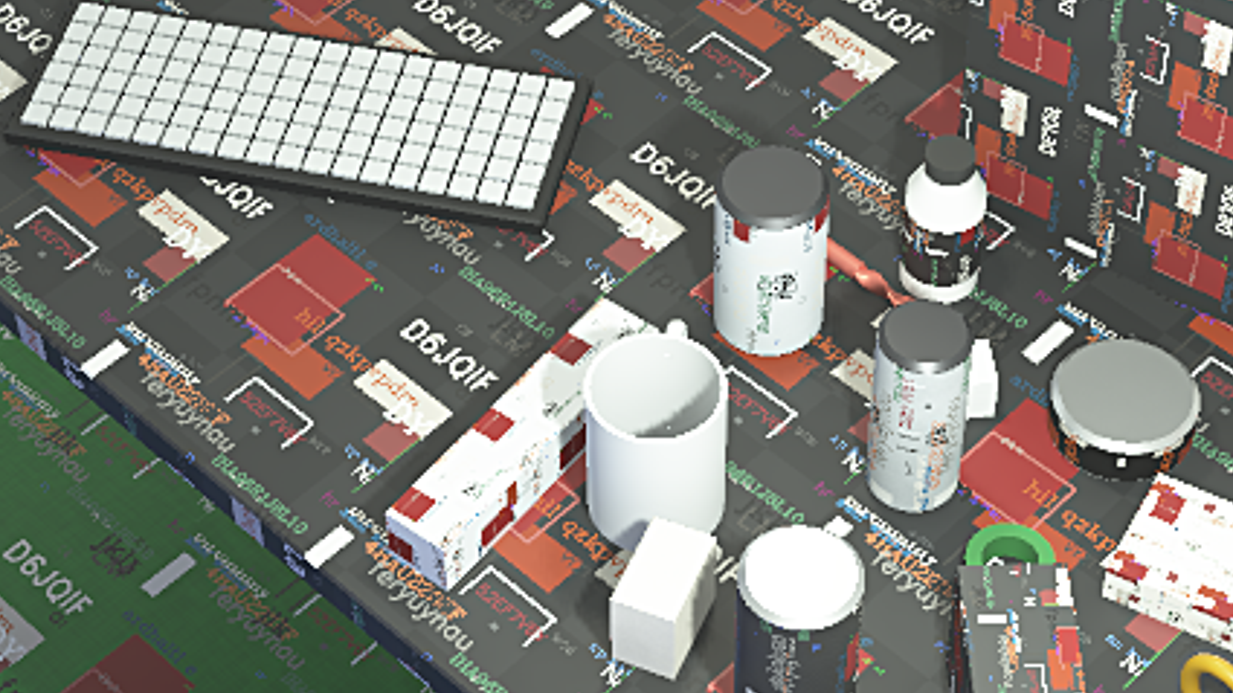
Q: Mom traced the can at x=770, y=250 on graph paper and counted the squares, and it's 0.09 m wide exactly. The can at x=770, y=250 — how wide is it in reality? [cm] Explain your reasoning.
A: Real size = 9.0 cm (from the question)
There's nothing to calculate: the width is 9.0 cm.
